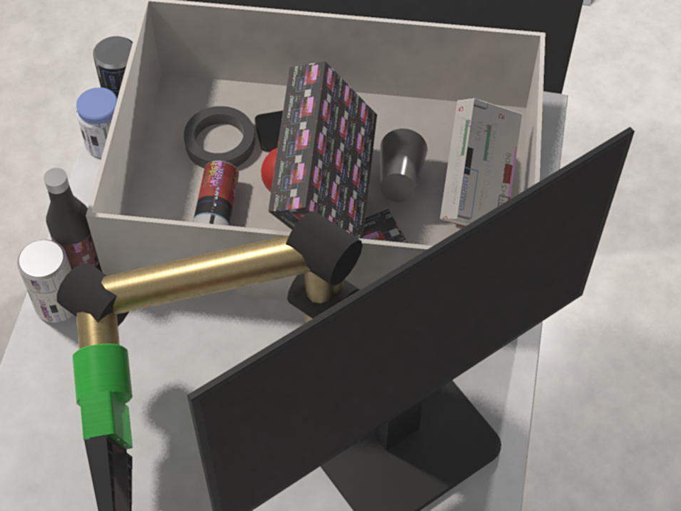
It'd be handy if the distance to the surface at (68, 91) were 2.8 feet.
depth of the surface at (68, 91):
10.4 feet
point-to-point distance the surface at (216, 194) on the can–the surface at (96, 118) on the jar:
0.7 feet
